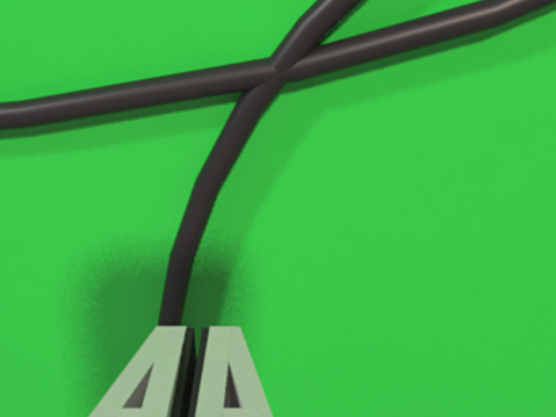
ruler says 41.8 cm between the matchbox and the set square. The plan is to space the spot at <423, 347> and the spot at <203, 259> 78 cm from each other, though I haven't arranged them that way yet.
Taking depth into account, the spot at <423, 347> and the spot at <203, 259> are 5.8 cm apart.
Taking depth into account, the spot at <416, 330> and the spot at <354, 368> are 1.9 cm apart.
